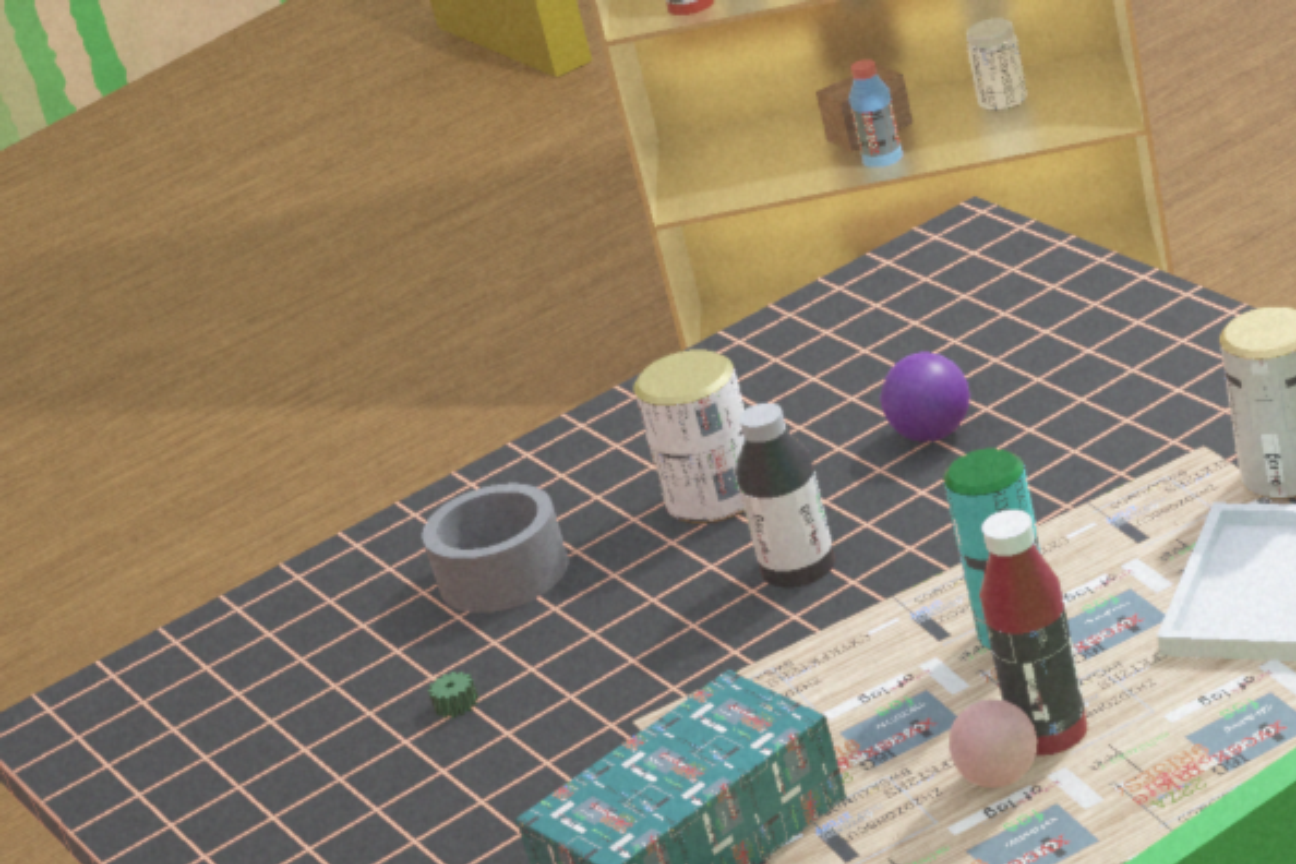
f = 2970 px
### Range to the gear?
Around 204 cm.

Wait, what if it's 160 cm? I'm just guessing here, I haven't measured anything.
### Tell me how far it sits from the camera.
Around 204 cm.

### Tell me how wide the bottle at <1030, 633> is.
Around 5 cm.

